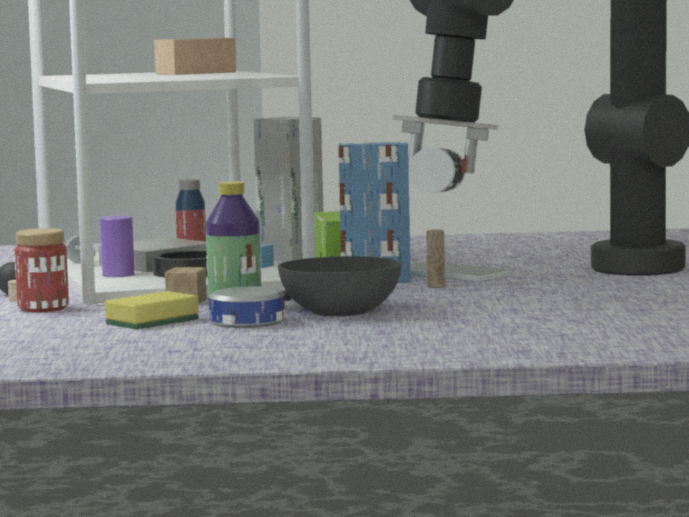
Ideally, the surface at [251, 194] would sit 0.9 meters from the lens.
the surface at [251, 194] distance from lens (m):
7.9
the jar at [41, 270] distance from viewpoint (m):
2.1
